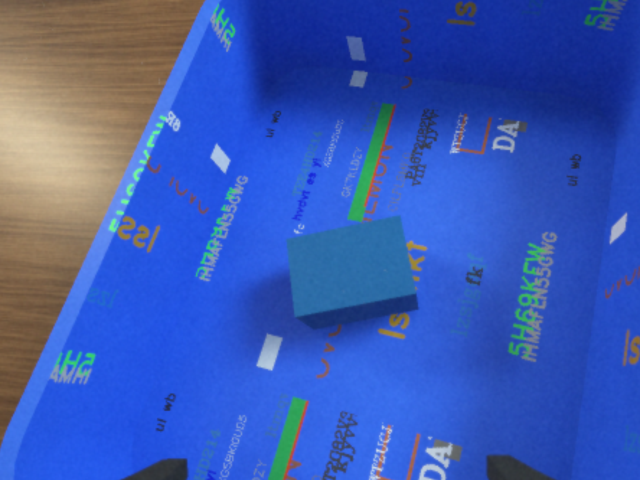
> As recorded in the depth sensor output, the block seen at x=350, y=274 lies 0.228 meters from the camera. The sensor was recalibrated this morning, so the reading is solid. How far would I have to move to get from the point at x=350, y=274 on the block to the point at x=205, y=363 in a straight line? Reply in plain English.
Going straight from the point at x=350, y=274 on the block to the point at x=205, y=363 covers 0.114 meters.
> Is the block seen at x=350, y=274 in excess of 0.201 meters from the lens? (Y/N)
Y.
